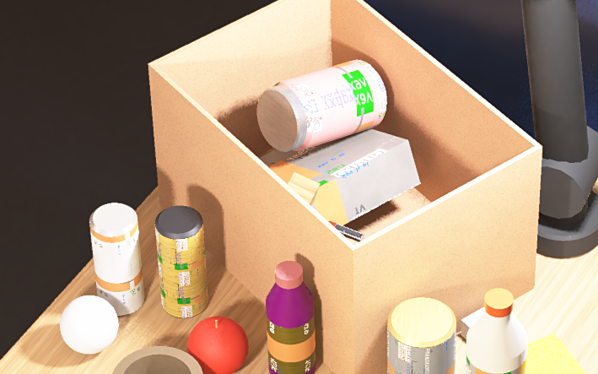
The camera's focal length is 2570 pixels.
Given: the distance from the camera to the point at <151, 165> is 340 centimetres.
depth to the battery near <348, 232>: 223 centimetres
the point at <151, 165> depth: 340 centimetres
